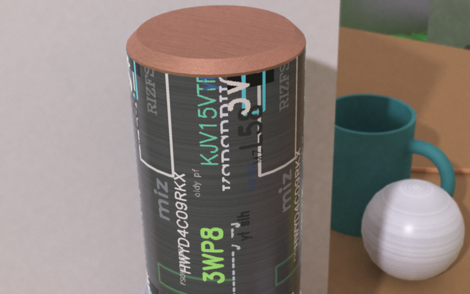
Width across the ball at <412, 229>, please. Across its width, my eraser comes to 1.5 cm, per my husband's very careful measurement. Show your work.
Distance ≈ 50.9 cm
Edges: (376, 193), (449, 266)
Size in the image = √((449 - 376)² + (266 - 193)²) = 103 px
Focal length ≈ 790 px
Physical size = distance × size in the image / focal length = 50.9 × 103 / 790 = 6.6 cm
